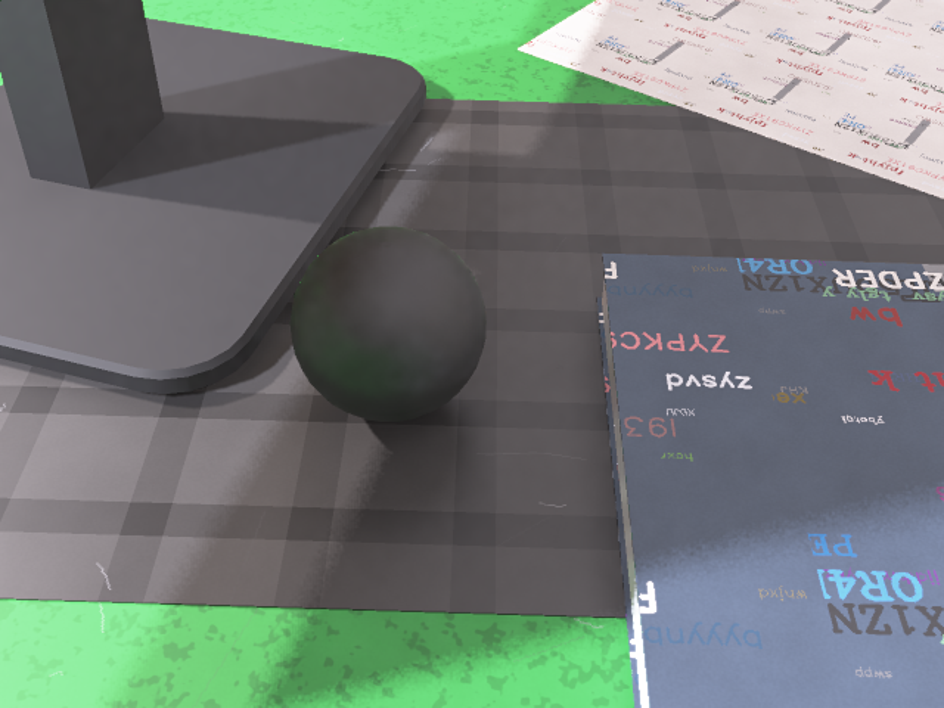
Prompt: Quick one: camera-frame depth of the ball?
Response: Looks like 28.8 centimeters.

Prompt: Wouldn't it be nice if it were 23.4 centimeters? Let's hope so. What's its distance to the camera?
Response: I'd say 28.8 centimeters.

